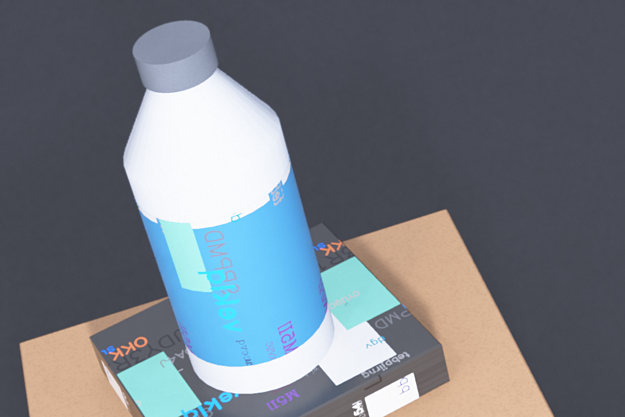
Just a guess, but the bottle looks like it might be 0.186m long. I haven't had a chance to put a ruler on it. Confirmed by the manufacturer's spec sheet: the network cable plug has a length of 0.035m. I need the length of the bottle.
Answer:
0.159m
